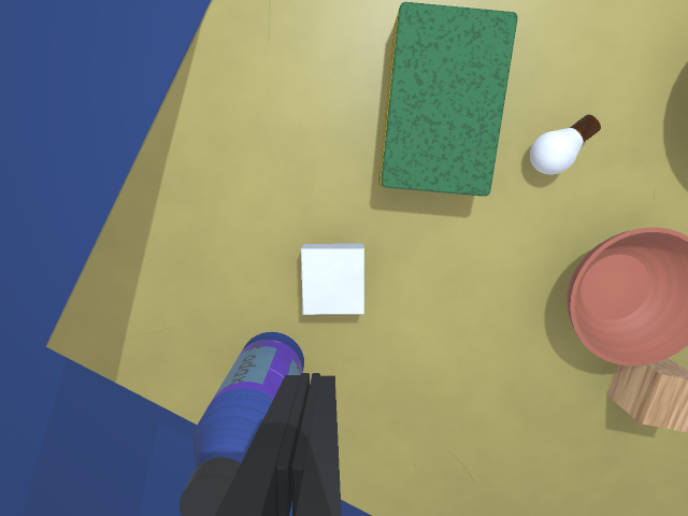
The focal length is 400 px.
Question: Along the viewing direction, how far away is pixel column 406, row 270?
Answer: 300 mm

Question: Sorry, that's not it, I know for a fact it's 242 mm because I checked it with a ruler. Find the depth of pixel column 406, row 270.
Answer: 242 mm

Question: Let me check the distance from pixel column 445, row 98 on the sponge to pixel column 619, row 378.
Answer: 201 mm

